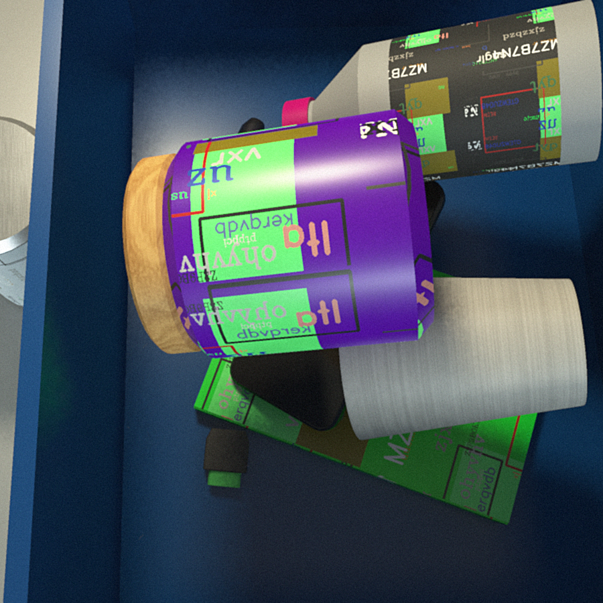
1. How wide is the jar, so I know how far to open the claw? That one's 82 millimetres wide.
82 millimetres
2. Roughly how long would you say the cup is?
76 millimetres
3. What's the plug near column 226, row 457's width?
19 millimetres
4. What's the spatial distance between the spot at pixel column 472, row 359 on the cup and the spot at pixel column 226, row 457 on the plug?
132 millimetres
